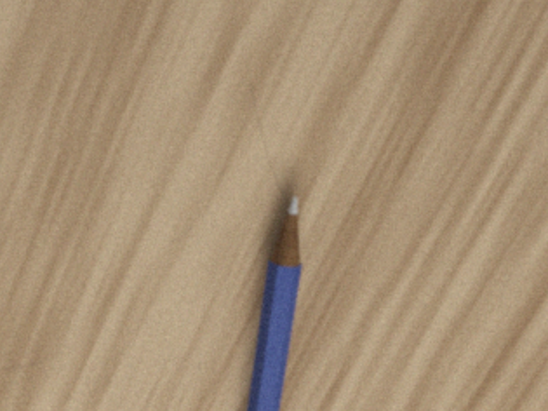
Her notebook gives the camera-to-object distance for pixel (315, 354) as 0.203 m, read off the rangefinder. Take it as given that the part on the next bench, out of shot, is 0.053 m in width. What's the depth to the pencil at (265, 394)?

0.196 m from the camera.

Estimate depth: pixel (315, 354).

0.203 m from the camera.

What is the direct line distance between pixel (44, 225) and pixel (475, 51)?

Straight line: 0.114 m.

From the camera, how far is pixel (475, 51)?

0.188 m.

